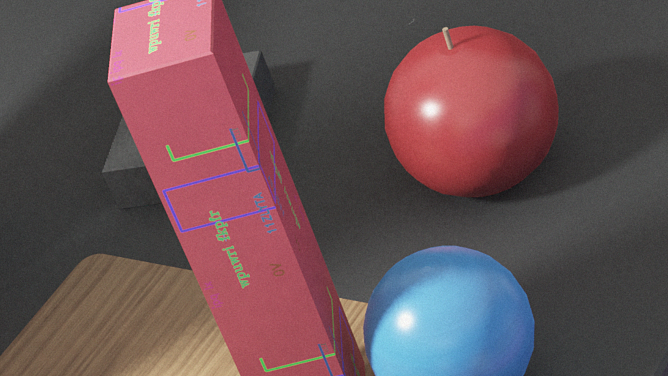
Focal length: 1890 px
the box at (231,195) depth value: 0.672 m
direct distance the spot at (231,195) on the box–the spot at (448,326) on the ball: 0.098 m
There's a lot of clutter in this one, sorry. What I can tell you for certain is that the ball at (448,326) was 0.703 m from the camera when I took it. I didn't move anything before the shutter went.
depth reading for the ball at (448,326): 0.703 m
